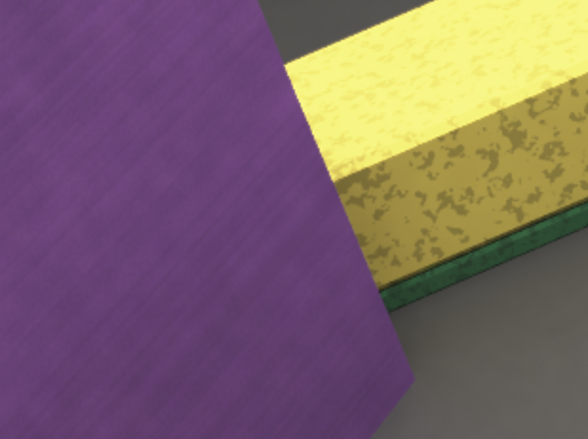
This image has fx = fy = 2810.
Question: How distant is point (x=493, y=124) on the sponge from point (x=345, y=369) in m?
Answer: 0.074 meters

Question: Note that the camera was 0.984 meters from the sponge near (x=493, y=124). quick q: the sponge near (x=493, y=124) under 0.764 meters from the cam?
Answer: no

